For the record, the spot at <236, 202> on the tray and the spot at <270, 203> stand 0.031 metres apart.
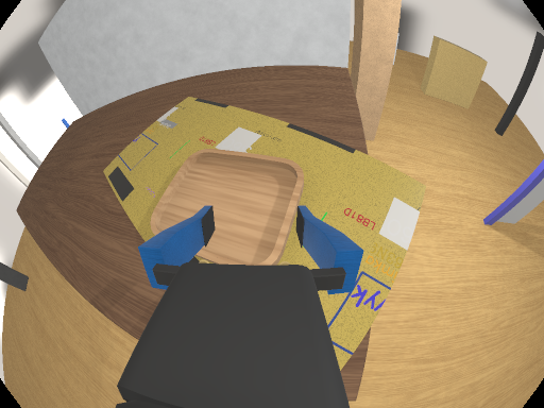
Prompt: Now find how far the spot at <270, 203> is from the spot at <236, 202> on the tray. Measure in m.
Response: 0.031 metres

